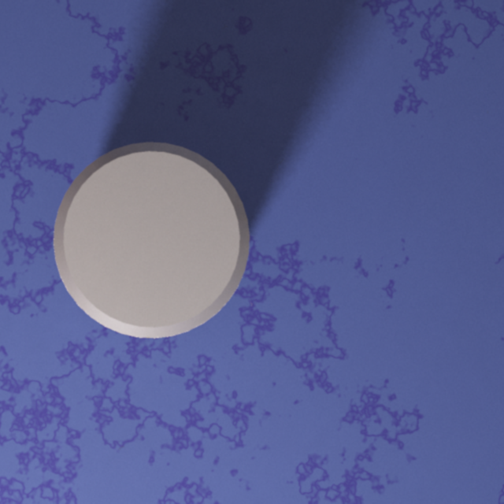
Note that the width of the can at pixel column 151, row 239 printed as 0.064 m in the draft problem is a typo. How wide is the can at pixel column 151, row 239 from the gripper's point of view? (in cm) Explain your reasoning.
Distance from the camera: about 45.4 cm
Opposite edges: (70, 185), (232, 294)
Span in the image = sqrt((232 - 70)^2 + (294 - 185)^2) = 195 px
Focal length: about 1210 px
True span = distance from the camera * span in the image / focal length = 45.4 * 195 / 1210 = 7.3 cm
